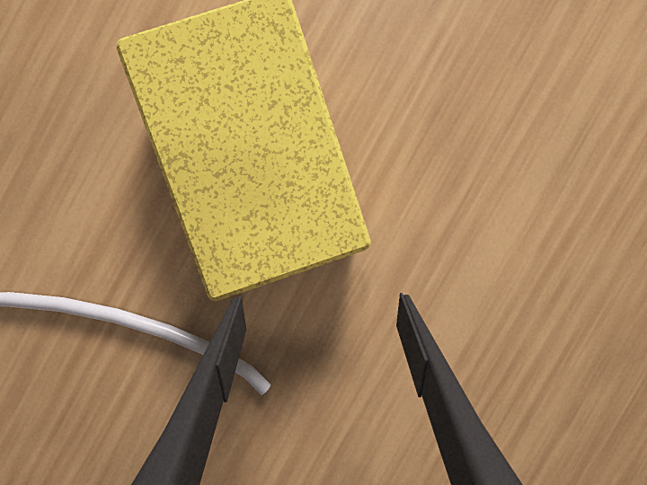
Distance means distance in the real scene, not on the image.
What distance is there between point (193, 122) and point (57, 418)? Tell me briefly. Roughly 16.6 centimeters.
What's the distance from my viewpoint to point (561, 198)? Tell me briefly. It's about 18.1 centimeters away.
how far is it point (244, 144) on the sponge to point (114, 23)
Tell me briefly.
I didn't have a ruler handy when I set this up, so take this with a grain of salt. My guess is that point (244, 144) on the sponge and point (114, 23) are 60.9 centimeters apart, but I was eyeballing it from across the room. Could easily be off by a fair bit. Around 10.2 centimeters.
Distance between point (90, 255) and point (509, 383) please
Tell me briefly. They're about 23.1 centimeters apart.
